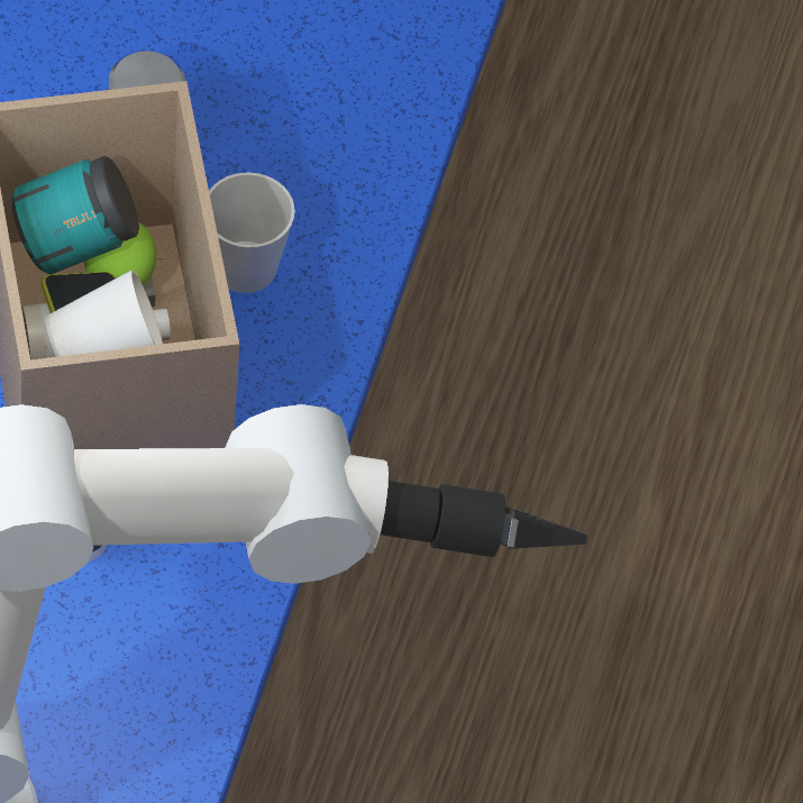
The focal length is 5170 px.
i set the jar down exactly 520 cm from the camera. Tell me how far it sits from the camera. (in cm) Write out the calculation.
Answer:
Depth = 520.0 cm (given)
No estimate is needed, so the answer is 520.0 cm.
